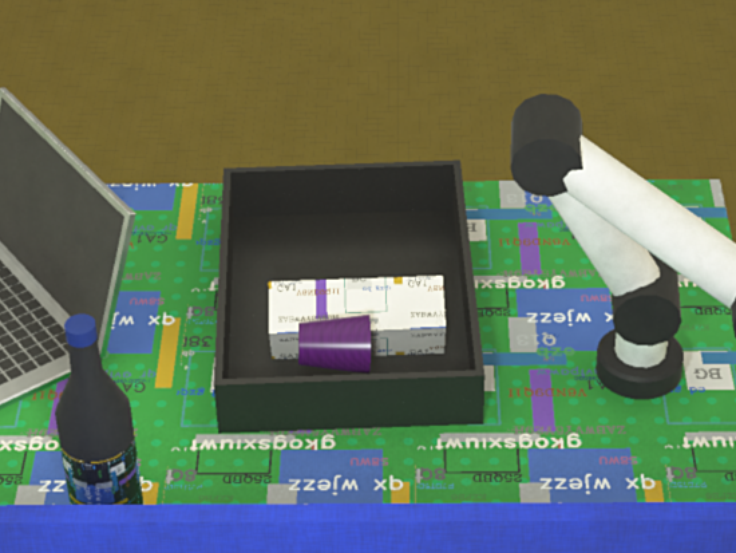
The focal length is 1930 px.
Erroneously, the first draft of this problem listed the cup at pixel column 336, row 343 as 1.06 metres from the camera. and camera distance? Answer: 2.15 metres
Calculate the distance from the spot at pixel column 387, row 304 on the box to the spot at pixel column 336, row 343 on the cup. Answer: 0.1 metres
